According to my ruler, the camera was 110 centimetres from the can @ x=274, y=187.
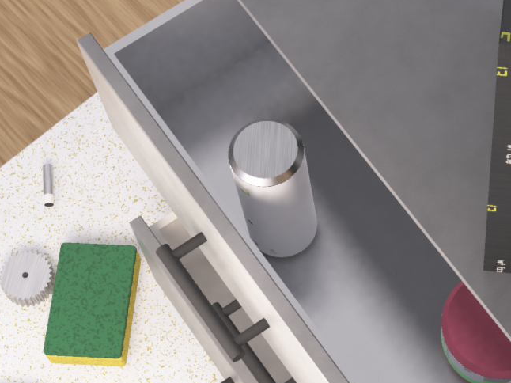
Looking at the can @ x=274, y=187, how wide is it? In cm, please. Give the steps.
Distance from the camera = 110.0 cm (your figure)
Edges: (239, 196), (308, 179)
Size in pixels = sqrt((308 - 239)^2 + (196 - 179)^2) = 71 px
Focal length ≈ 1510 px
Physical size = distance from the camera * size in pixels / focal length = 110.0 * 71 / 1510 = 5.2 cm
